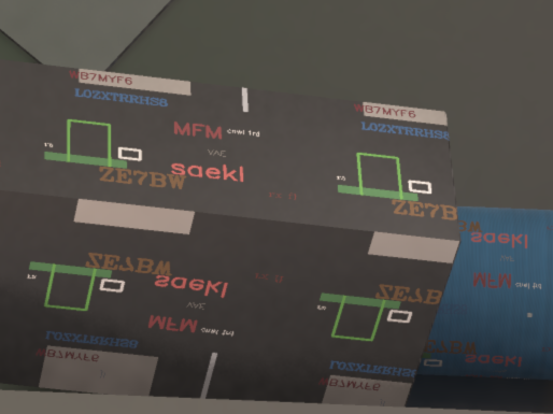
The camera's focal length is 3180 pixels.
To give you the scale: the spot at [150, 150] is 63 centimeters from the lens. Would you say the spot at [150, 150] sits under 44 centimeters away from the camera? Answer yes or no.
no
